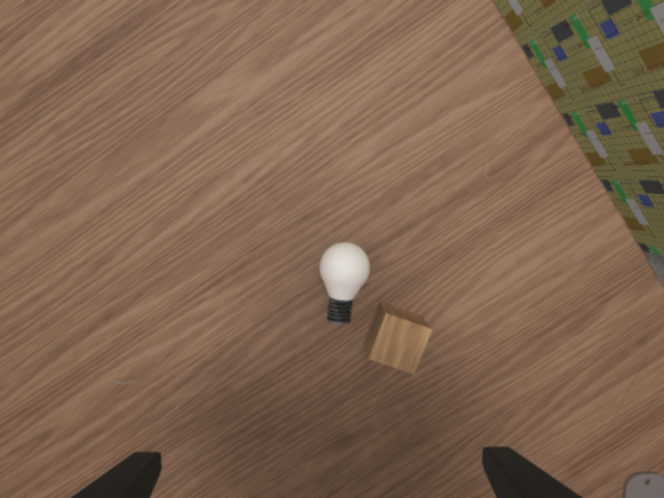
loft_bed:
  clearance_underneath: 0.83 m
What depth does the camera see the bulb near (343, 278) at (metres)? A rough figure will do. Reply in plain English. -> Roughly 0.28 m.
